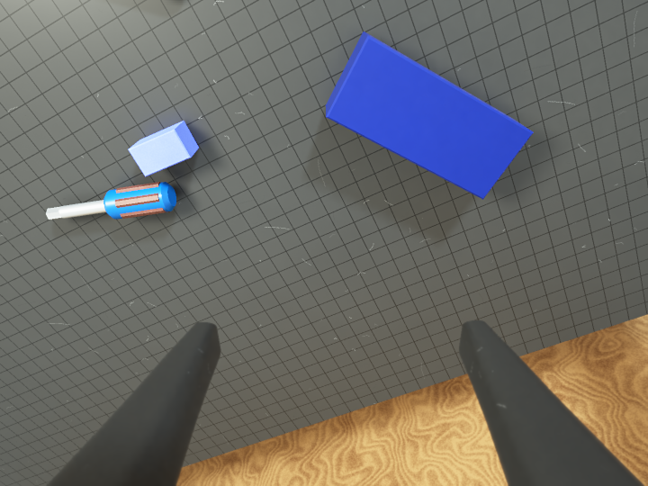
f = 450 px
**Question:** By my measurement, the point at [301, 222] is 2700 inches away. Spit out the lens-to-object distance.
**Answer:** Roughly 12.8 inches. The 2700 inches figure must have the wrong number or unit.

